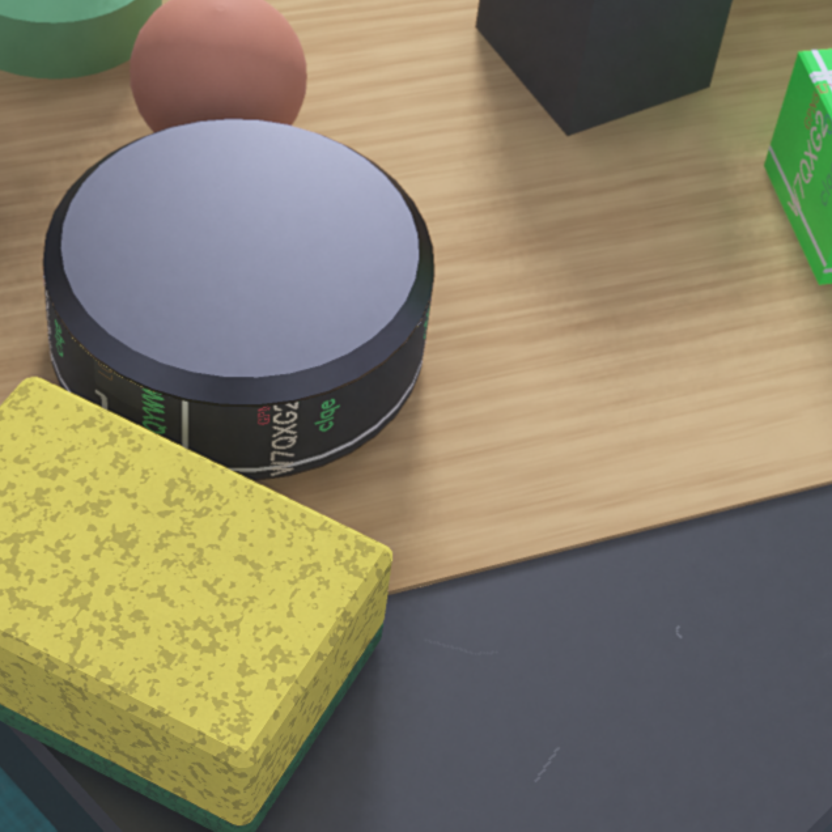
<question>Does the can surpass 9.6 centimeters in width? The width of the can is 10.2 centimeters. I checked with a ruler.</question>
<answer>yep</answer>
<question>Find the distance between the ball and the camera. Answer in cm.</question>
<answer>55.4 centimeters</answer>
